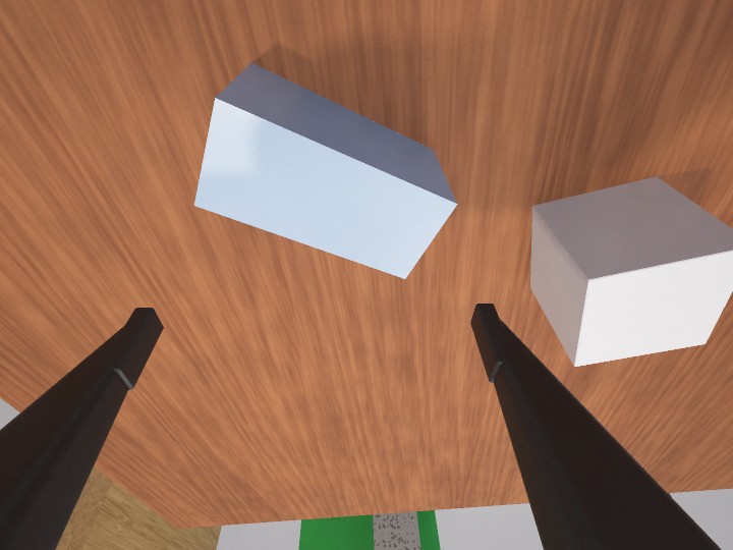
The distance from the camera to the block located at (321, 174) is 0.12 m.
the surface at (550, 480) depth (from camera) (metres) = 0.064
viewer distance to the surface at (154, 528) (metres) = 1.065
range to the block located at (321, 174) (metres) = 0.12
